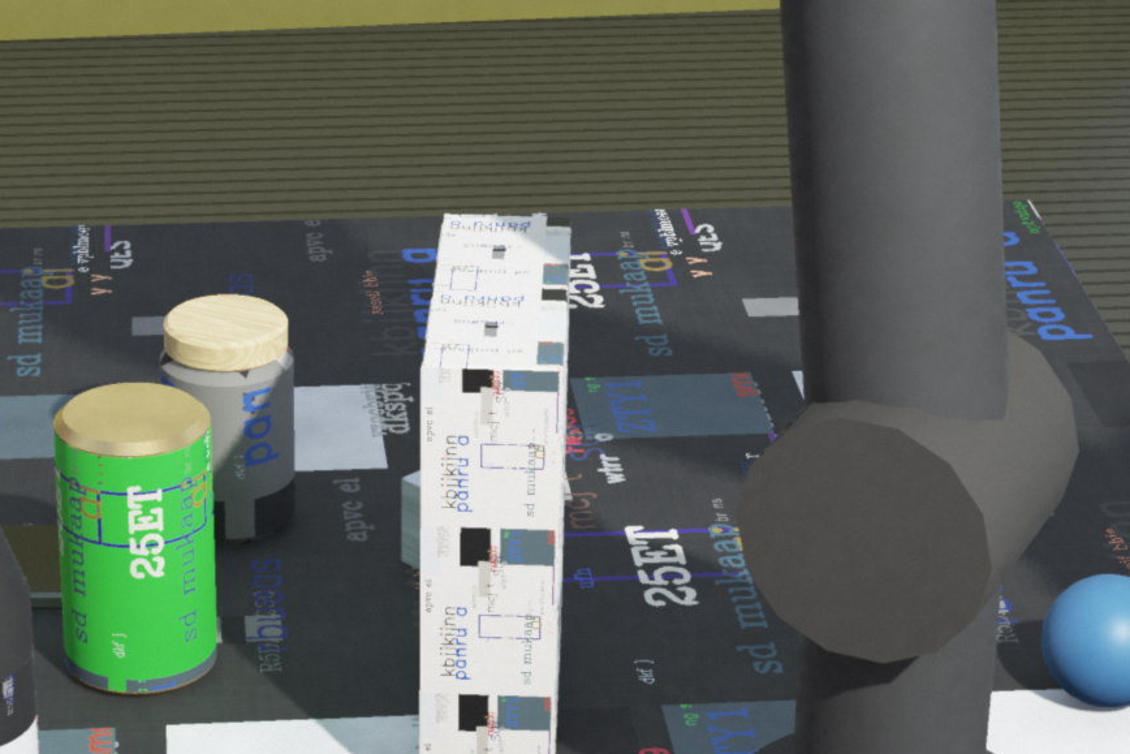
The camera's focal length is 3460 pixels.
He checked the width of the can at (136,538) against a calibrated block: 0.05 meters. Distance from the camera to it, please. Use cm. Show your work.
Real span = 5.0 cm (as stated)
Opposite edges: (58, 542), (212, 537)
Apparent span = √((212 - 58)² + (542 - 537)²) = 154 px
Distance from the camera = focal length × real span / apparent span = 3460 × 5.0 / 154 = 112.3 cm
